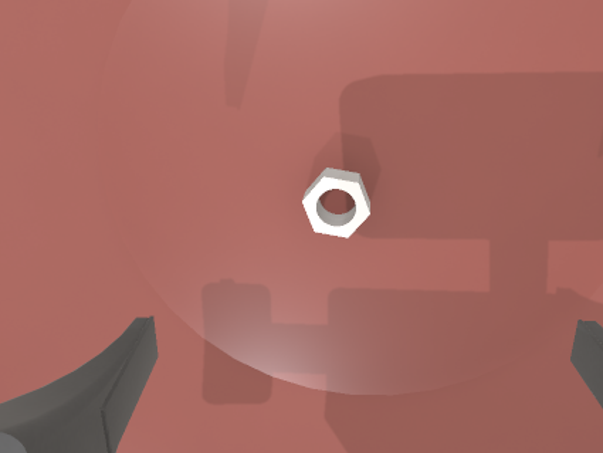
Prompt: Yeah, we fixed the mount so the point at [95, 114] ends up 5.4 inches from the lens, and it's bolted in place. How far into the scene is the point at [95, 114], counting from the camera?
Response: 5.4 inches

